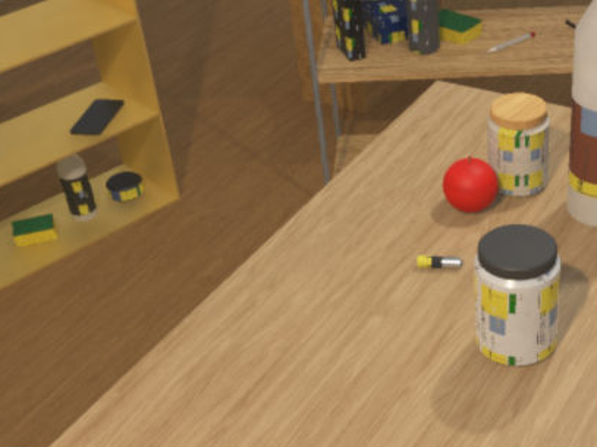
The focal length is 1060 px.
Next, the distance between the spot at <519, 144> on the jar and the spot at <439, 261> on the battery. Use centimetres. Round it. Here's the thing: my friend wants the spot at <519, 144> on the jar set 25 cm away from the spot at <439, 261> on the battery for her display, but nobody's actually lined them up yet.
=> 19 cm or so.
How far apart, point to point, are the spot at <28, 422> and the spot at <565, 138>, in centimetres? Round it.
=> It comes to 114 cm.
